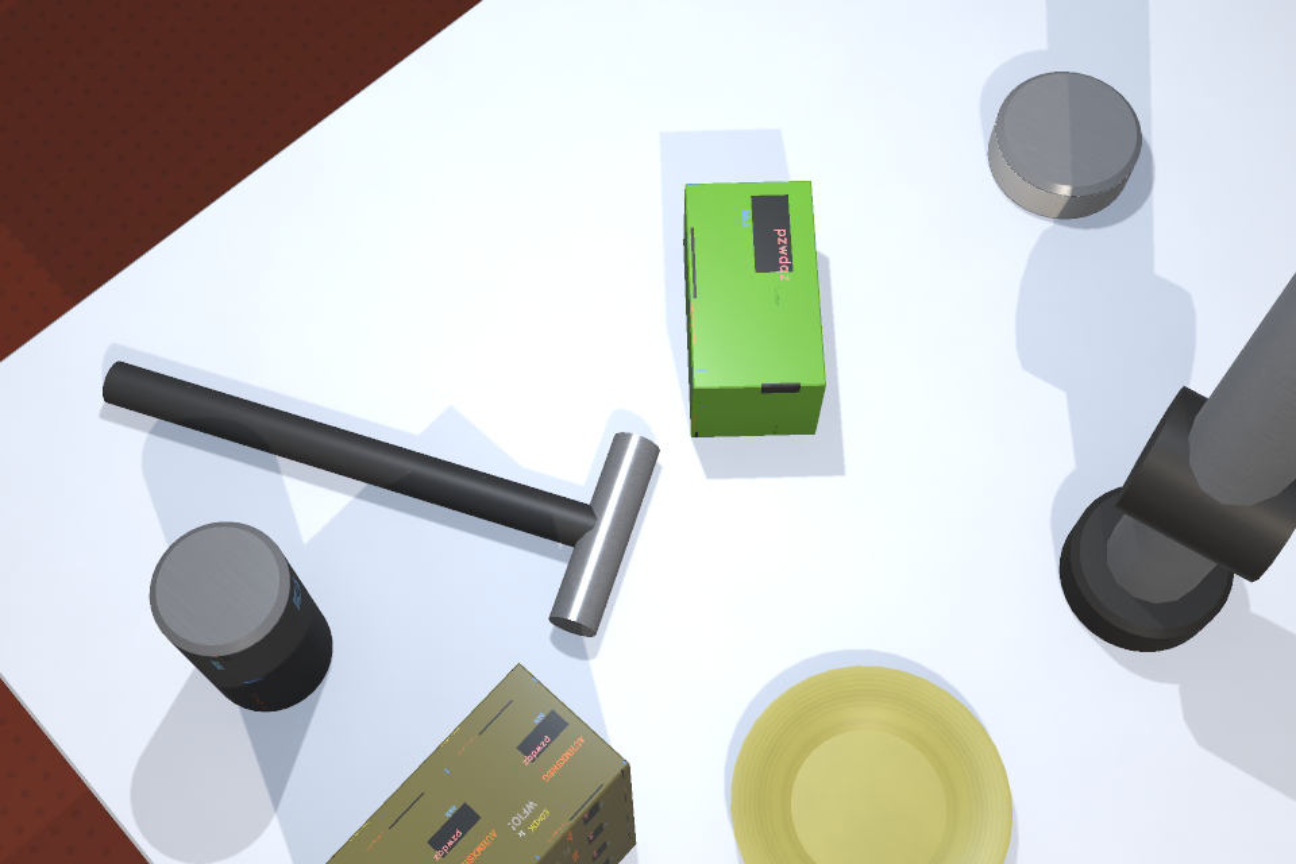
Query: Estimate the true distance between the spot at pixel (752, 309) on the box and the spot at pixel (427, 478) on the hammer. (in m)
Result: 0.198 meters or so.
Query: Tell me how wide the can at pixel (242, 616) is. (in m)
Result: I'd estimate 0.064 meters.
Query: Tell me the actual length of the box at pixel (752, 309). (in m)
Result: Probably 0.139 meters.
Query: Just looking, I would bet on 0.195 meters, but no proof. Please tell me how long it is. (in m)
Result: It's about 0.139 meters long.
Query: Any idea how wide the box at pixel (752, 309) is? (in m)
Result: 0.071 meters, roughly.
